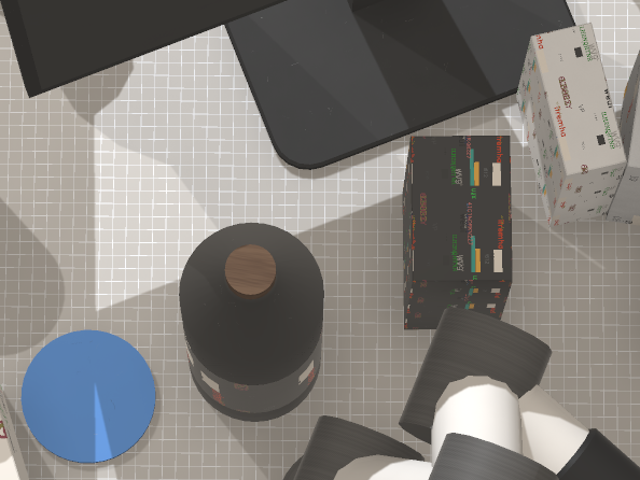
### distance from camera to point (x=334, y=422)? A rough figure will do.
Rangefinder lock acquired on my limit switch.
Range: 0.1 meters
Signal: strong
Maybe 2.4 meters.

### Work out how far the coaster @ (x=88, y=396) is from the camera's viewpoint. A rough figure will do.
2.6 meters.

